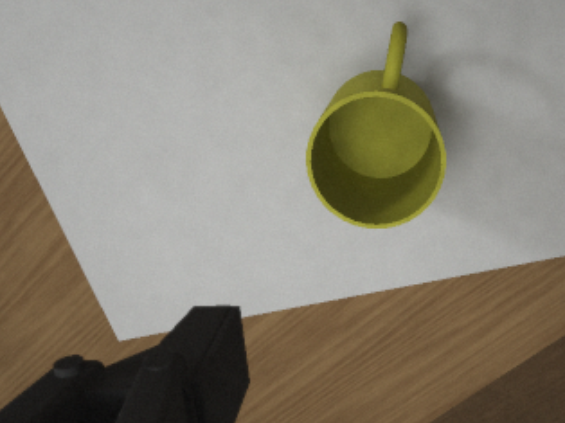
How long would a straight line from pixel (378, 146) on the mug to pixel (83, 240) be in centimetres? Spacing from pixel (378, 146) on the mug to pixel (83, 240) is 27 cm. According to the information above, 27 centimeters.
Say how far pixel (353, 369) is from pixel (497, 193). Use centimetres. 21.8 centimeters
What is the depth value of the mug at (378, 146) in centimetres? The camera is 44.4 centimeters from the mug at (378, 146).
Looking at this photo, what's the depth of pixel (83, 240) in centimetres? It's 52.7 centimeters away.
